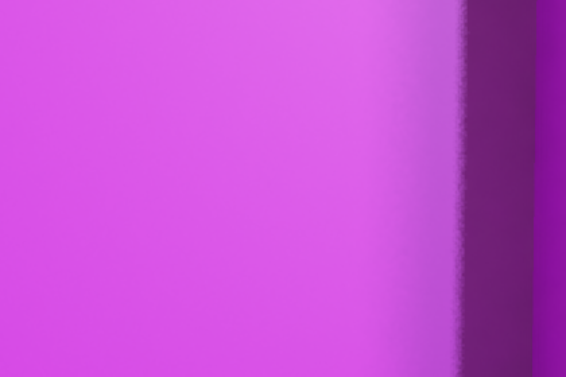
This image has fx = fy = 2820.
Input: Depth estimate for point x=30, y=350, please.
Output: 42.3 cm.
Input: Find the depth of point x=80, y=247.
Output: 42.3 cm.
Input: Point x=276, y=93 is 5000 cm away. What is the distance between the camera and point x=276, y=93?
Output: That 5000 cm doesn't fit this picture. I'd estimate 42.5 cm.
